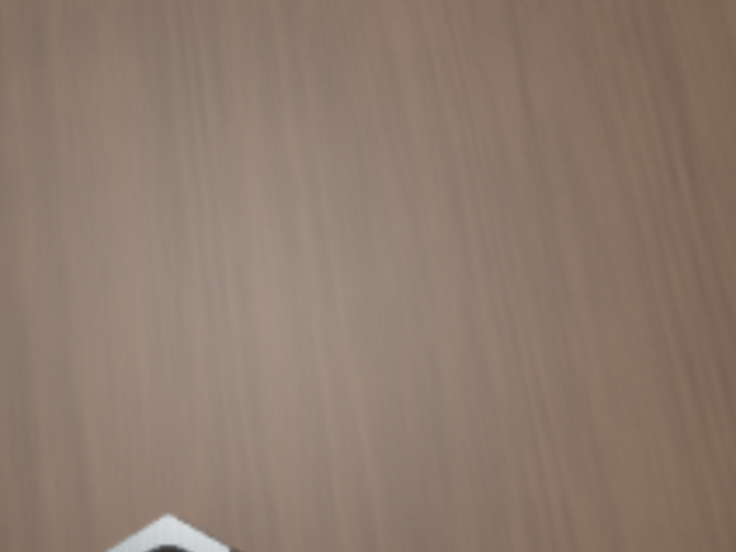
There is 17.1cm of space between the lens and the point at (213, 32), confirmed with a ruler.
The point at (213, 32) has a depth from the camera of 17.1cm.
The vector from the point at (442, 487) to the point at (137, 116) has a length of 8.3cm.
